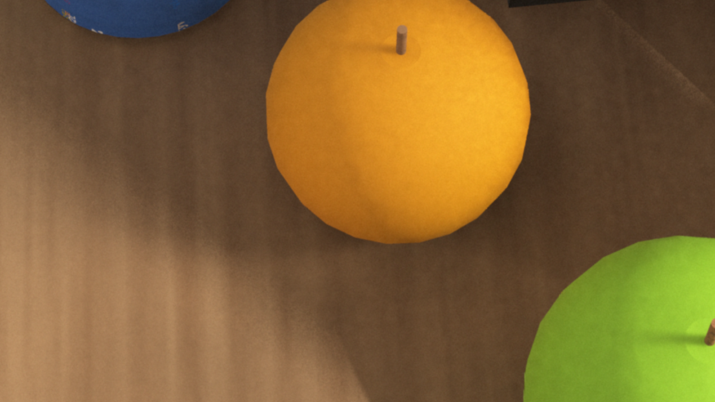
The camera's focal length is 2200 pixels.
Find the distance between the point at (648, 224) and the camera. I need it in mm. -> 587
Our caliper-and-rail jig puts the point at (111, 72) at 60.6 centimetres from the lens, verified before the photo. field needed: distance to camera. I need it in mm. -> 606
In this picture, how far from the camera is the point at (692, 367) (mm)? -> 492
